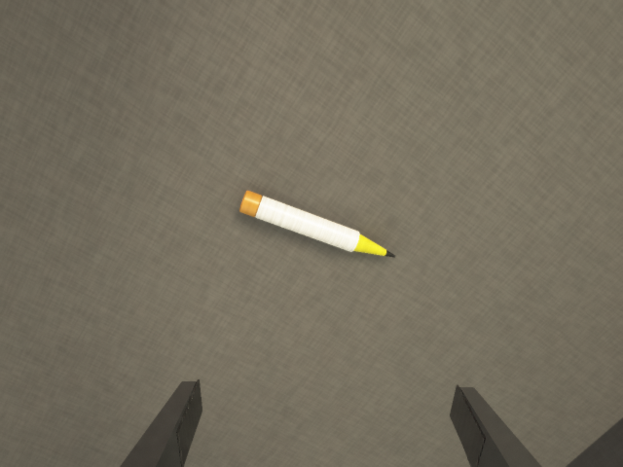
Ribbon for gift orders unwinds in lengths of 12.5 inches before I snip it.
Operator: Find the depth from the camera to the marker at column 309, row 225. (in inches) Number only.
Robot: 10.7
